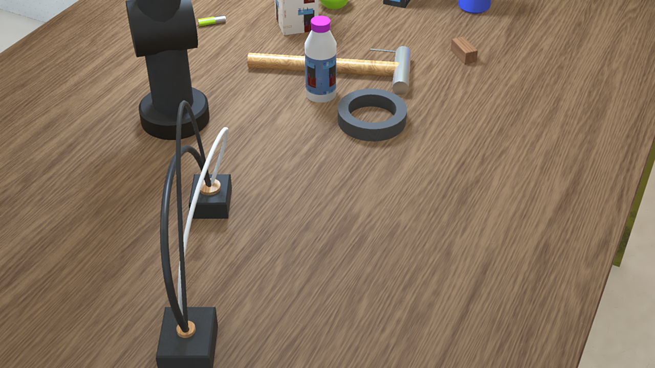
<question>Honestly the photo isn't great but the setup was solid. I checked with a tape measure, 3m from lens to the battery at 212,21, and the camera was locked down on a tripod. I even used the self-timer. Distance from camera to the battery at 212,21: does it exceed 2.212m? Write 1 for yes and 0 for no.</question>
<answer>1</answer>
